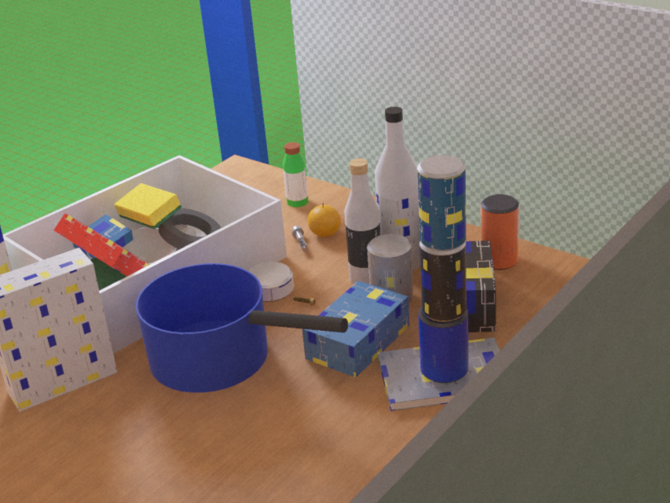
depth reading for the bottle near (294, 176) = 215 centimeters
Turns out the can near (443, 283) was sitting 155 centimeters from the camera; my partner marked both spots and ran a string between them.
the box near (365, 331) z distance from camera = 170 centimeters
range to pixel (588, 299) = 121 centimeters
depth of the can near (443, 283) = 155 centimeters
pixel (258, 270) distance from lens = 192 centimeters
